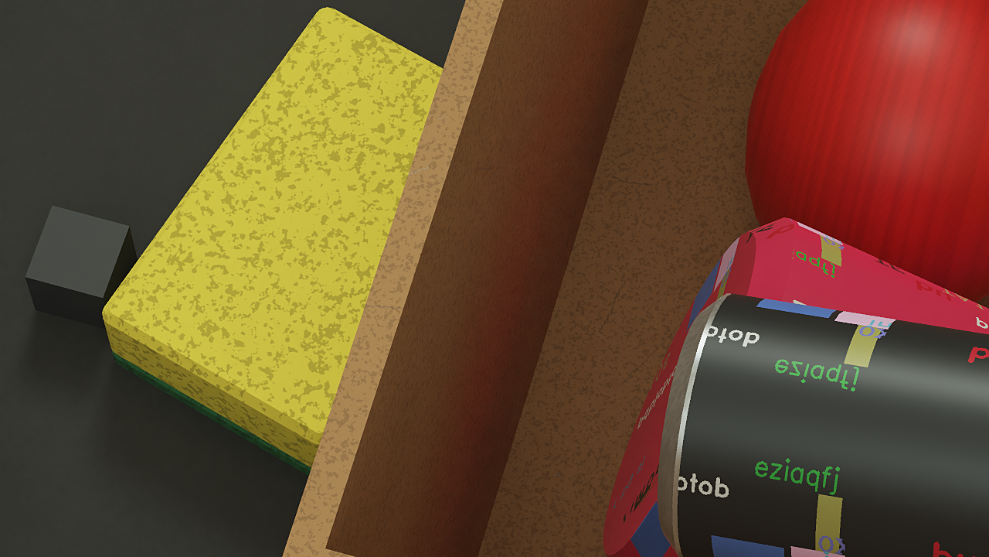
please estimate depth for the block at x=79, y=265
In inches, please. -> 35.6 in
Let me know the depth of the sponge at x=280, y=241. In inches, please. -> 35.3 in
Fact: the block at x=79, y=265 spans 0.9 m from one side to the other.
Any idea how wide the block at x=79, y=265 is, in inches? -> I think there's been a mix-up: it looks like 0.9 in, not 0.9 m.
